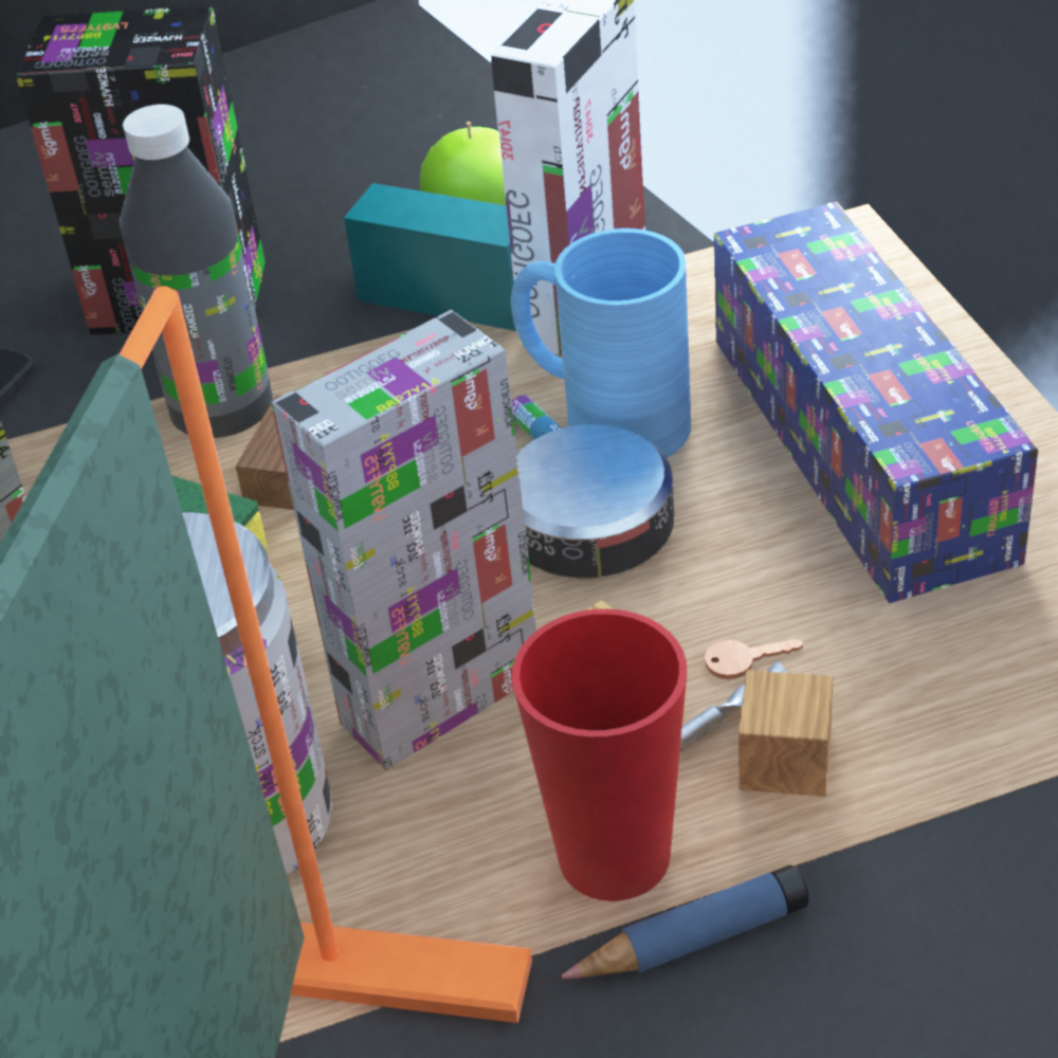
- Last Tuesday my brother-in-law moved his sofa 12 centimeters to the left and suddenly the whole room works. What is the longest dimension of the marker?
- ~11 centimeters
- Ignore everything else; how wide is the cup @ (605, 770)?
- ~6 centimeters
